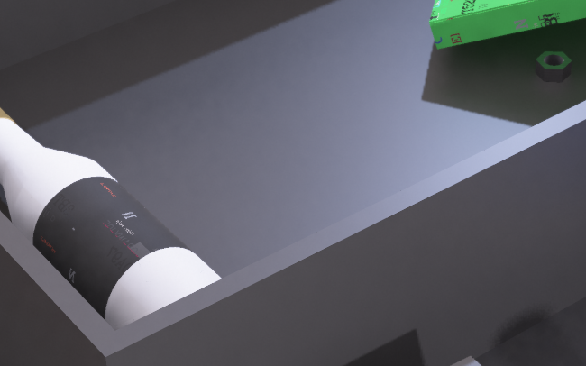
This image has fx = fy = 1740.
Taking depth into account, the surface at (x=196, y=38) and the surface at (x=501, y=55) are 7.8 inches apart.
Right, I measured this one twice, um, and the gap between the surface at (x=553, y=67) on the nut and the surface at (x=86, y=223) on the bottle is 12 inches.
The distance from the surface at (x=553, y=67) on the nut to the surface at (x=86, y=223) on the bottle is 12 inches.
